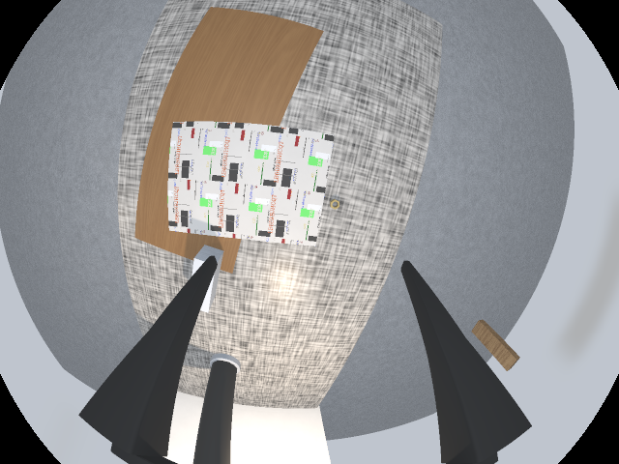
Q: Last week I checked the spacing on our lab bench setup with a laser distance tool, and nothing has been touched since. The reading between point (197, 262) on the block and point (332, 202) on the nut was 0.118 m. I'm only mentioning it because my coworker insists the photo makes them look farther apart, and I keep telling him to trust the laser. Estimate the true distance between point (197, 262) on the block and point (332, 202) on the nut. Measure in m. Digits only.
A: 0.118
